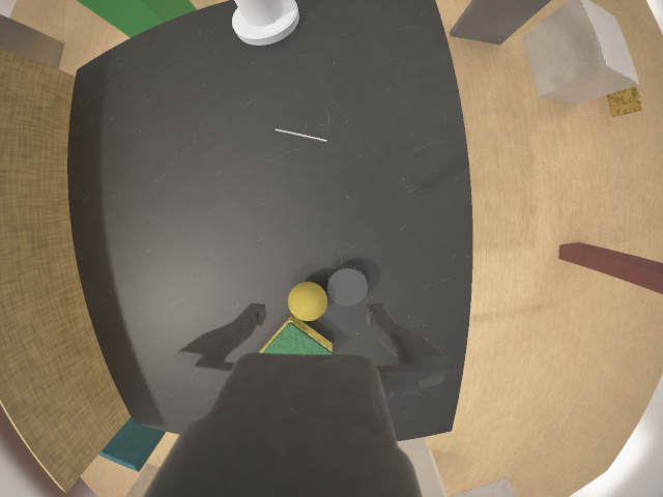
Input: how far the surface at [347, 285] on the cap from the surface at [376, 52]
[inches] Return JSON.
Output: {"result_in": 11.7}
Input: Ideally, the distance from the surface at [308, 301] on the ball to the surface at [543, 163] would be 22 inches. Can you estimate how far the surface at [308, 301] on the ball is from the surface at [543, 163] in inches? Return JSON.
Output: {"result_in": 62.2}
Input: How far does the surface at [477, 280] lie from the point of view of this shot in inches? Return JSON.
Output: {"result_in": 50.4}
